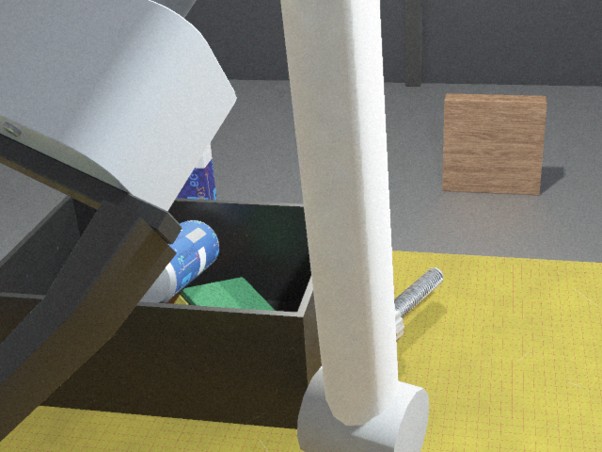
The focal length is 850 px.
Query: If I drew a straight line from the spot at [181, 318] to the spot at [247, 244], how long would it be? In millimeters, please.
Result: Looks like 198 mm.
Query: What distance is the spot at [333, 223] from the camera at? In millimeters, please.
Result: The camera is 491 mm from the spot at [333, 223].
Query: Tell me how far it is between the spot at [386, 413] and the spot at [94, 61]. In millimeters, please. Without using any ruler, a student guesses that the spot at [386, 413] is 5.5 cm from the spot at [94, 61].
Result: approx 405 mm
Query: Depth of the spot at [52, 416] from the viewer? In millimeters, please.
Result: The spot at [52, 416] sits about 784 mm away.
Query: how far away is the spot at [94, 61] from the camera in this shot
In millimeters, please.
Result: I'd estimate 222 mm.
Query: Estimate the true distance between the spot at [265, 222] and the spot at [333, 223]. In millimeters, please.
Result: Close to 394 mm.
